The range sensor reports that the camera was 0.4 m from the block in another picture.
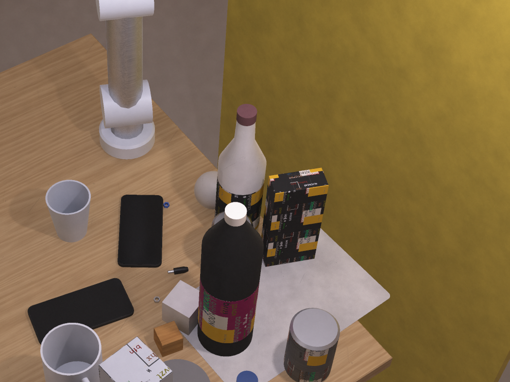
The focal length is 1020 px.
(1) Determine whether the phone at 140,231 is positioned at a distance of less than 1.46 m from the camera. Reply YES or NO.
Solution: NO.
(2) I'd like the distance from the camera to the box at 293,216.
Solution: 1.61 m.
